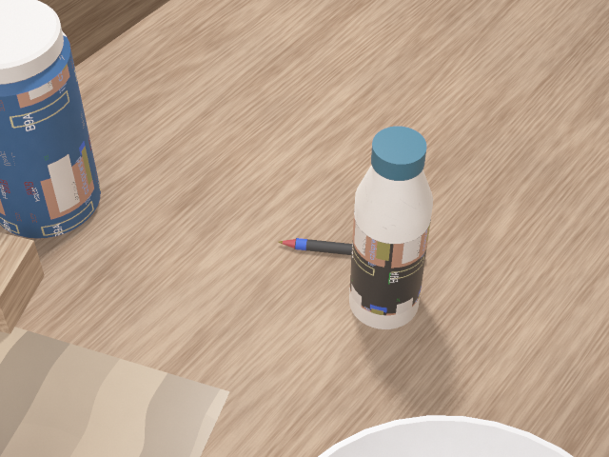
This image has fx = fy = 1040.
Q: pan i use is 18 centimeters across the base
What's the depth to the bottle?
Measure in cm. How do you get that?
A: Actual size ≈ 4.4 cm
Edge pixels: (353, 225), (428, 230)
Apparent size = √((428 - 353)² + (230 - 225)²) = 75 px
Depth = focal length · actual size / apparent size = 1040 · 4.4 / 75 = 61.0 cm
